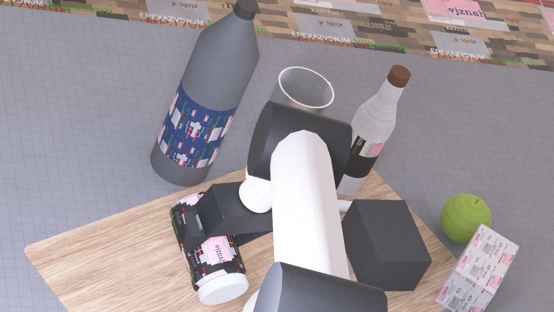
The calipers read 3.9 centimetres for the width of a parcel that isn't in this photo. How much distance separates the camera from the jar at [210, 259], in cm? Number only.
175
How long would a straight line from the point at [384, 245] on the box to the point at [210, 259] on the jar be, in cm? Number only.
36
